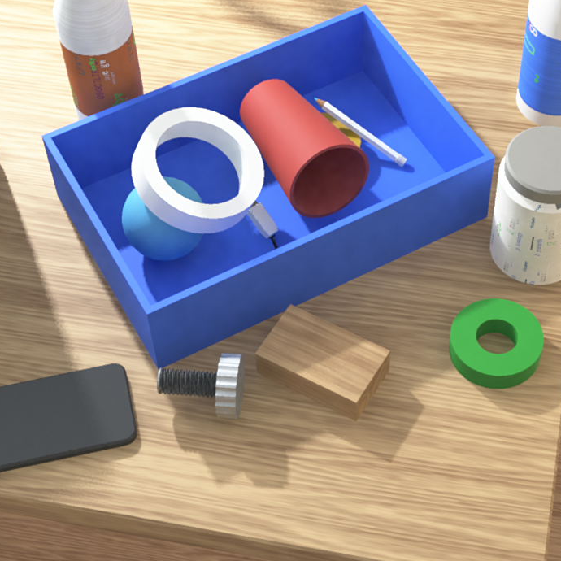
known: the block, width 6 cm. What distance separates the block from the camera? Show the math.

True span = 6.0 cm (from the question)
Edge pixels: (305, 396), (339, 327)
Span in the image = sqrt((339 - 305)^2 + (396 - 327)^2) = 77 px
Focal length: about 1400 px
Distance = focal length * true span / span in the image = 1400 * 6.0 / 77 = 109.1 cm
